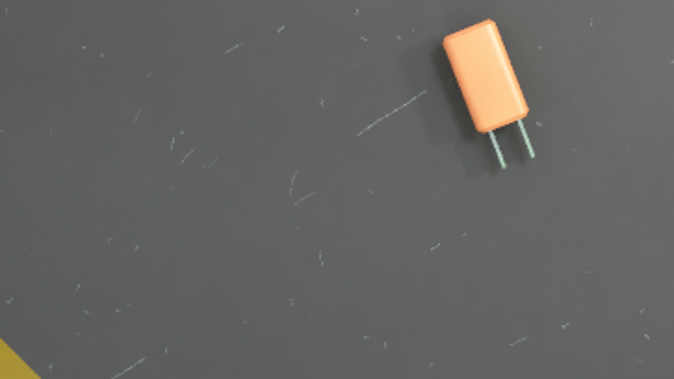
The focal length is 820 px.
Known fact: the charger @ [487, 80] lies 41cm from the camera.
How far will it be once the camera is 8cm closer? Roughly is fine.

33cm

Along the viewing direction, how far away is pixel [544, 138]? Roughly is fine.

about 43cm

